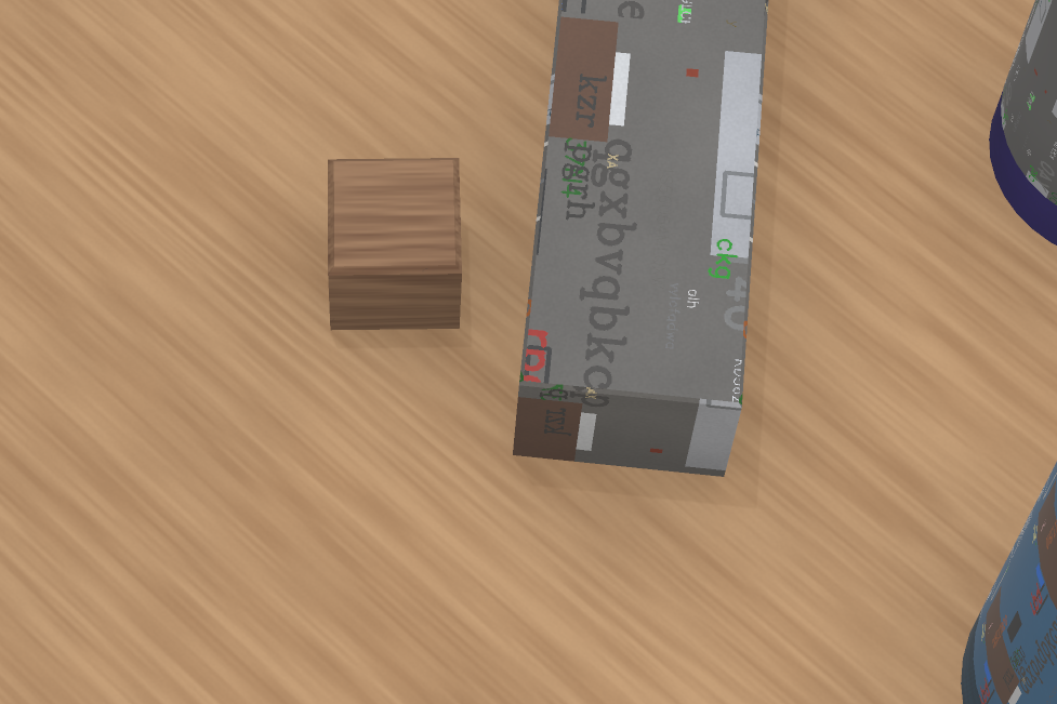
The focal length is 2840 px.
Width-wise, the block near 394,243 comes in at 2.9 cm.
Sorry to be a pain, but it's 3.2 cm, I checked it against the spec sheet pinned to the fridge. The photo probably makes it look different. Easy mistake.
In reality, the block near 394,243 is 3.2 cm wide.
